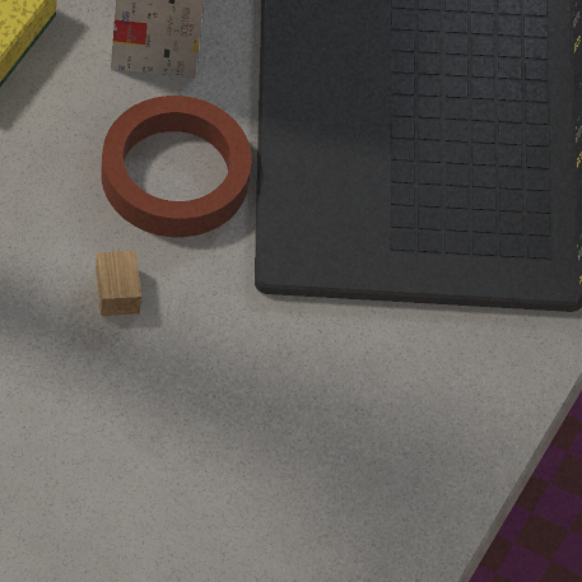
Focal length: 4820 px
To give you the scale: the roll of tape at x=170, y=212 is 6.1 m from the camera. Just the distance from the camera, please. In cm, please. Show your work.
Distance from the camera ≈ 610.0 cm (as stated)
There's nothing to calculate: the depth is 610.0 cm.
